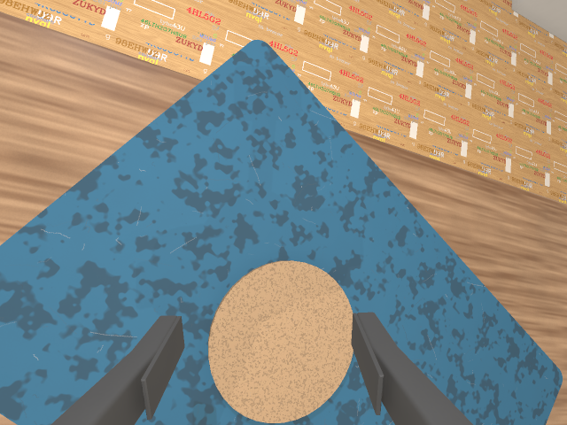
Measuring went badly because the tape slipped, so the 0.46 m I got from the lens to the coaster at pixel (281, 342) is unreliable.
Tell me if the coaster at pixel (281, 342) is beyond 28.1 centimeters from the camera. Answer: no
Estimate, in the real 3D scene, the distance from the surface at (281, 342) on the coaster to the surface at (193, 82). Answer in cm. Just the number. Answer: 18.3
